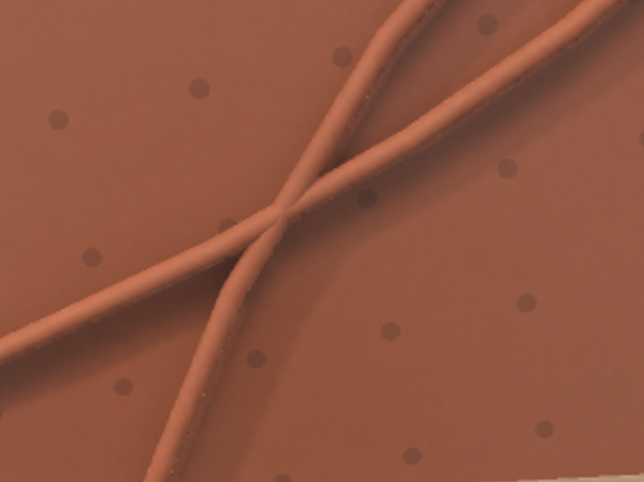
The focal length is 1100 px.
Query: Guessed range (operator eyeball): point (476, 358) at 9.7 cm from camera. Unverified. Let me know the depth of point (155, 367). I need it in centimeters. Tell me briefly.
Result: The camera is separated from point (155, 367) by 13.6 cm.
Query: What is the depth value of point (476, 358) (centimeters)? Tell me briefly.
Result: The depth at point (476, 358) is 14.1 cm.
